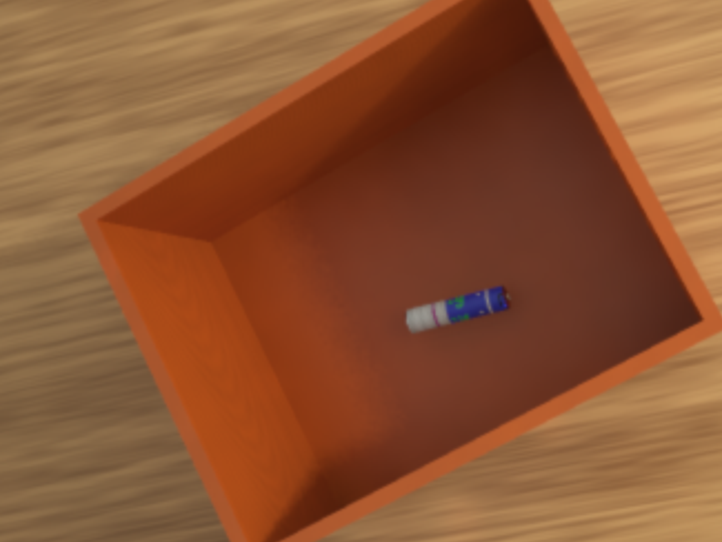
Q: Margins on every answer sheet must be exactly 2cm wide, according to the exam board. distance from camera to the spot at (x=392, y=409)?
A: 42.4cm
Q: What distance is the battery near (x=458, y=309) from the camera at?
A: 40.6cm
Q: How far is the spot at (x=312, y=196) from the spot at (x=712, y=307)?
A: 20.2cm
